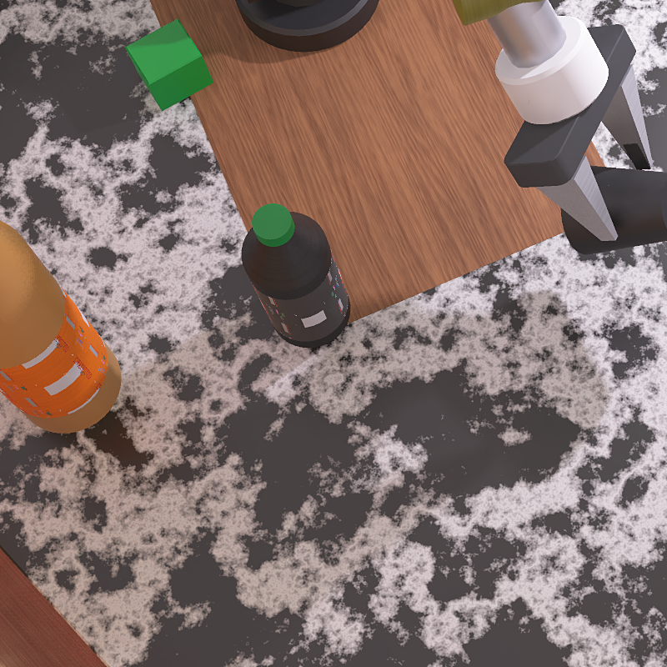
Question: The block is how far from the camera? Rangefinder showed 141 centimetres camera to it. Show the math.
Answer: Depth ≈ 141.0 cm (your figure)
Answer: 141.0 cm
